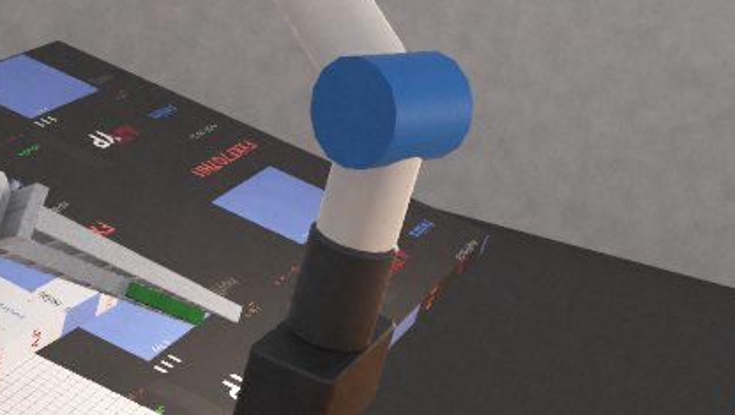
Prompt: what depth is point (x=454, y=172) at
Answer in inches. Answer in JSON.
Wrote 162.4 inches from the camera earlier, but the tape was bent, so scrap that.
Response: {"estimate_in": 169.3}

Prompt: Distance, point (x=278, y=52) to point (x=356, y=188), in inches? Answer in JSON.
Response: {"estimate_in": 133}

